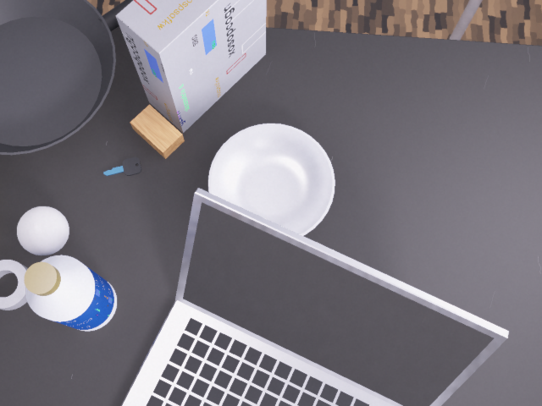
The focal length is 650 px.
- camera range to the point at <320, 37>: 869 mm
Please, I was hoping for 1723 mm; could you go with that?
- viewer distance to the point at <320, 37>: 869 mm
